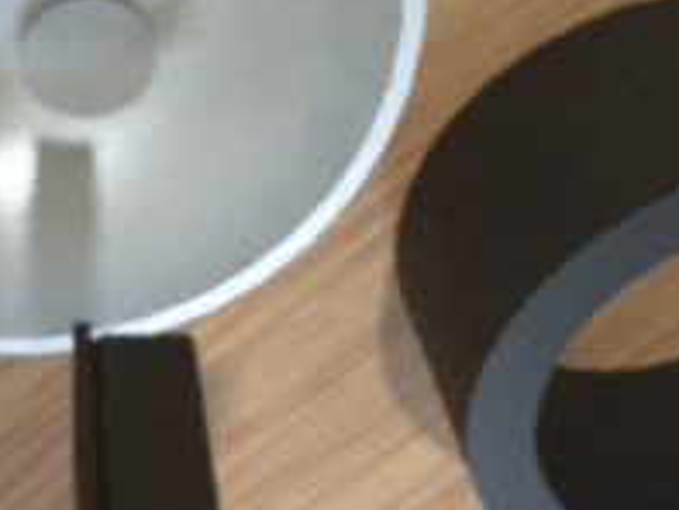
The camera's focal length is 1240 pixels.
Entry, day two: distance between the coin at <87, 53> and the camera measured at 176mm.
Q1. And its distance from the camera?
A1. 176mm

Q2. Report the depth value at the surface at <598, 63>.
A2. 188mm

